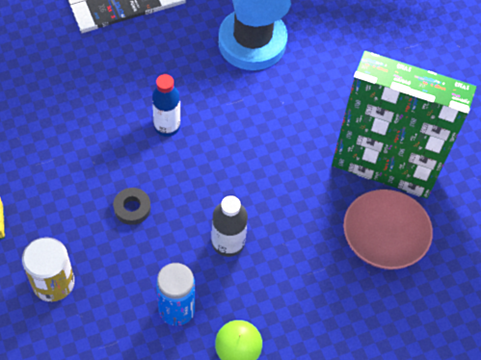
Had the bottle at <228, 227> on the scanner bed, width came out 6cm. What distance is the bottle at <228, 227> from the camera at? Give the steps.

Real size ≈ 6.0 cm (given)
Opposite edges: (212, 225), (245, 227)
Size in pixels = sqrt((245 - 212)^2 + (227 - 225)^2) = 33 px
Focal length ≈ 910 px
Depth = focal length * real size / size in pixels = 910 * 6.0 / 33 = 165.5 cm
